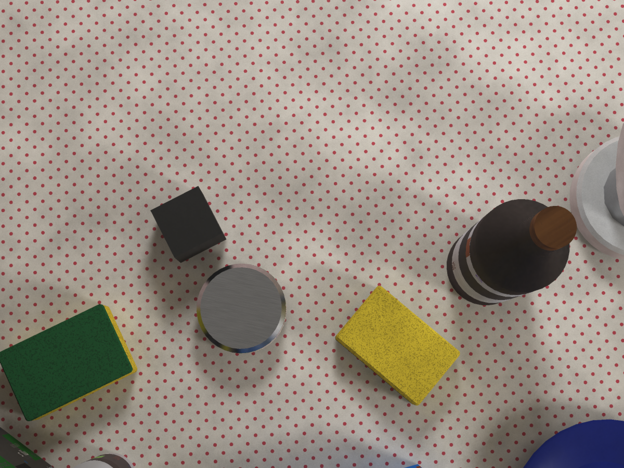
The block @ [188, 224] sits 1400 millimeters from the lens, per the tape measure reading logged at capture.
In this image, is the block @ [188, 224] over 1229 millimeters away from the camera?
yes
